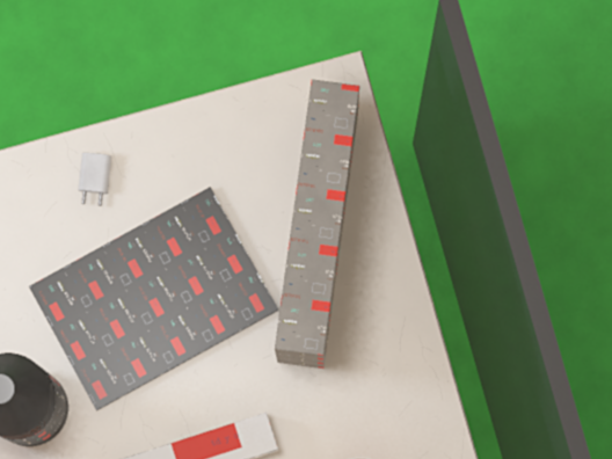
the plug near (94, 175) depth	3.35 m
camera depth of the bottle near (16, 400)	3.06 m
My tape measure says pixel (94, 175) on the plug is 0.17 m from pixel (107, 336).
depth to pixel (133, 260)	3.09 m
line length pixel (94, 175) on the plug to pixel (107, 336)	0.17 m
